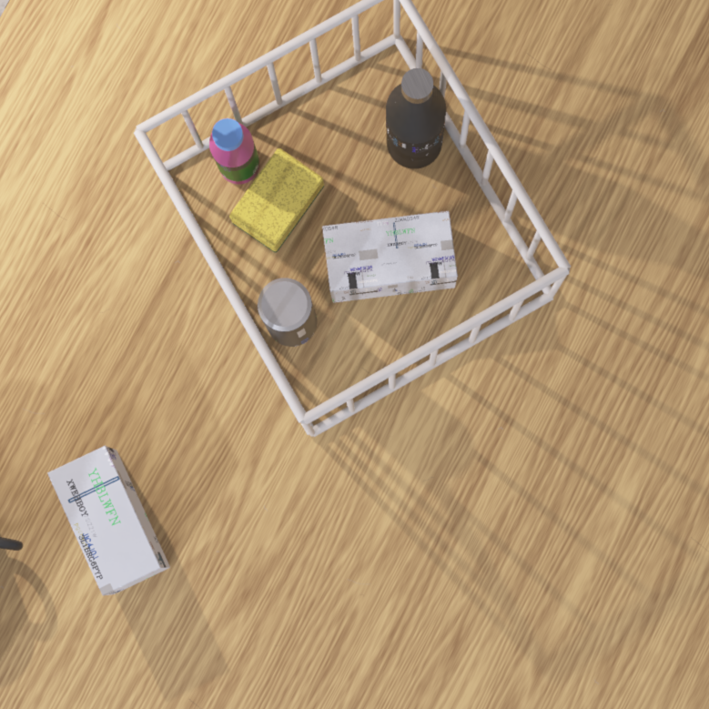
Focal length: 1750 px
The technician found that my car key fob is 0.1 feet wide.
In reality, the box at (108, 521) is 0.2 feet wide.
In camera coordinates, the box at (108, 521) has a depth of 5.7 feet.
